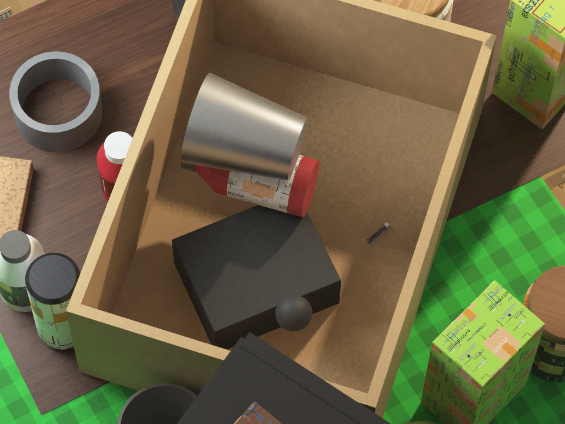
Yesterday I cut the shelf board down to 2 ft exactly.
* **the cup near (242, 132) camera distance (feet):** 7.2
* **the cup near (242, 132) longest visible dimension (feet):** 0.4
